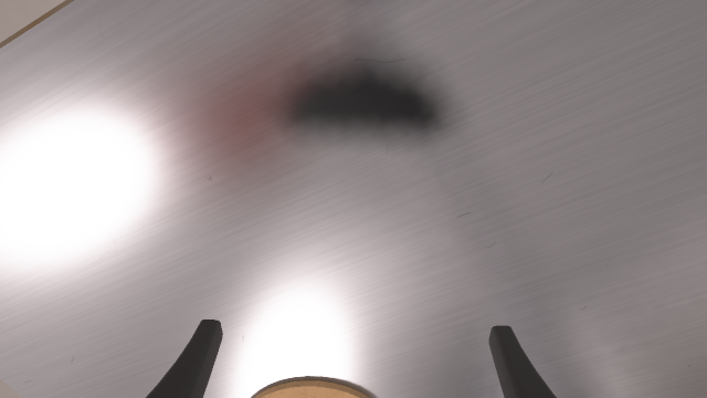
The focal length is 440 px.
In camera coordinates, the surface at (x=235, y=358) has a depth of 10.1 inches.
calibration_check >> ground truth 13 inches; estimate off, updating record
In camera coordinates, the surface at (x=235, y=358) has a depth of 13 inches.
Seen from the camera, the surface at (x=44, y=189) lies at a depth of 10.4 inches.
